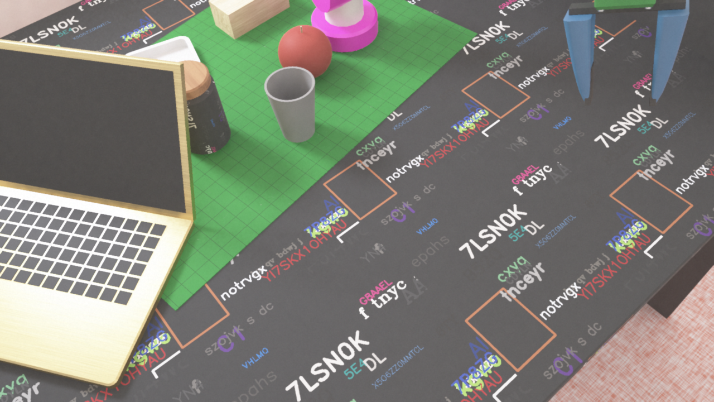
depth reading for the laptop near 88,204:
76.3 centimetres
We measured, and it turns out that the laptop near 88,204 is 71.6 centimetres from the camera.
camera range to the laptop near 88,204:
71.6 centimetres
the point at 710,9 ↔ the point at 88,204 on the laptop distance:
83.6 centimetres
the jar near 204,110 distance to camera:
70.6 centimetres
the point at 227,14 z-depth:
86.8 centimetres
